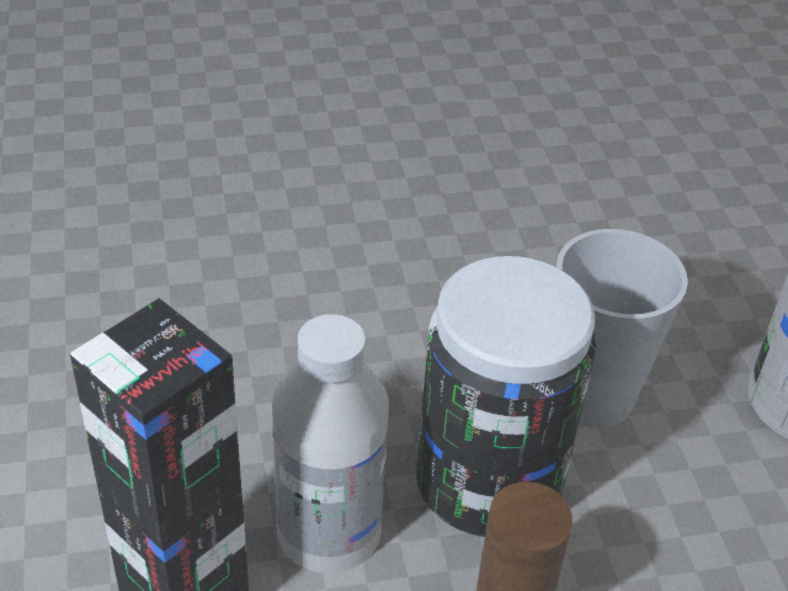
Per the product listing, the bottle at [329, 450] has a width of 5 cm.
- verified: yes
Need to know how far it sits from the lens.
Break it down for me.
Actual size = 5.0 cm (your figure)
Edges: (273, 443), (385, 443)
Size in the image = 385 − 273 = 112 px
Focal length ≈ 1220 px
Depth = focal length × actual size ÷ size in the image = 1220 × 5.0 ÷ 112 = 54.5 cm
